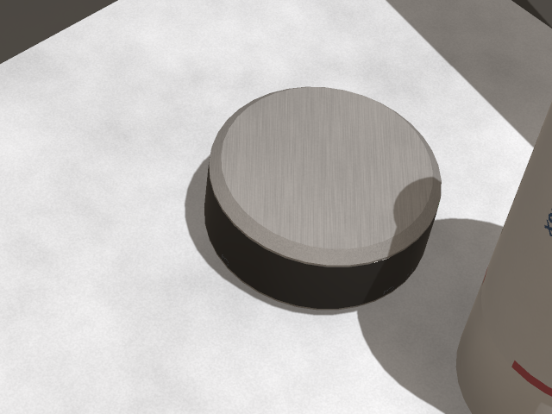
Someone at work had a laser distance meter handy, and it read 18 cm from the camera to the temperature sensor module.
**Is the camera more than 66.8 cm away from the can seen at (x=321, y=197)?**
No.

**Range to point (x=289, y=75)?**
About 54.9 cm.

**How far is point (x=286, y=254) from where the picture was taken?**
About 44.9 cm.

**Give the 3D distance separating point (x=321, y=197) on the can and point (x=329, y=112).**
About 4.2 cm.

